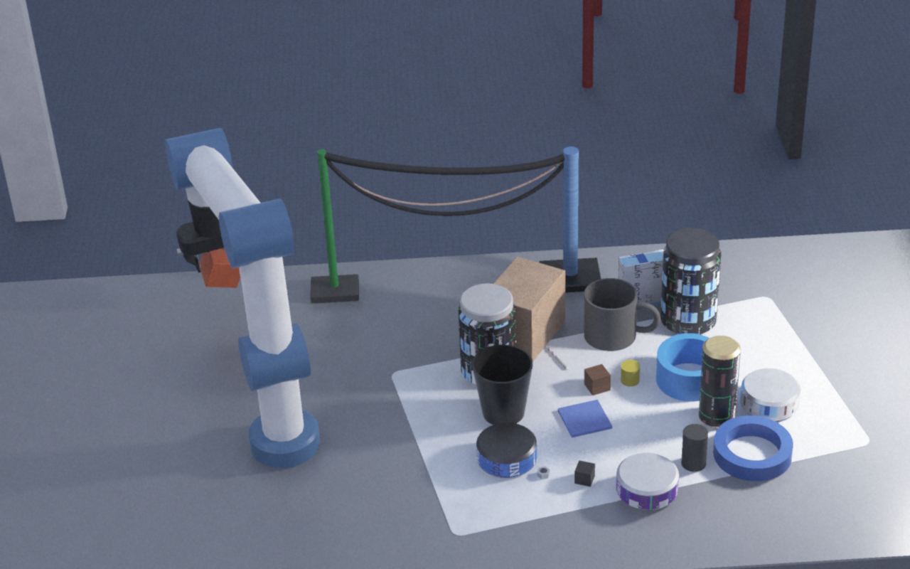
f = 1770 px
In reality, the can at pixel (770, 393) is 0.08 m wide.
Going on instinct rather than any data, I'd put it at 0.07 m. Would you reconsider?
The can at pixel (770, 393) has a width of 0.08 m.
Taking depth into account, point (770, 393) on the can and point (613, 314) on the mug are 0.26 m apart.
